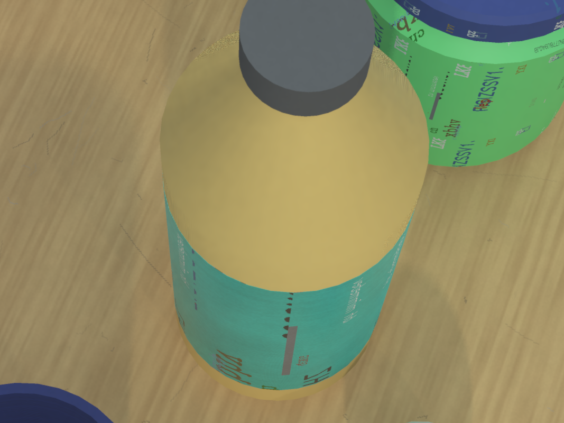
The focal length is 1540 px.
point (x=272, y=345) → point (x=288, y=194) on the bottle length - 95 mm.
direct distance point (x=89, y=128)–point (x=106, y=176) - 20 mm.
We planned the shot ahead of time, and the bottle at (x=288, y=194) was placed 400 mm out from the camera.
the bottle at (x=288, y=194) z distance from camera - 400 mm.
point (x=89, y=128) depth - 596 mm.
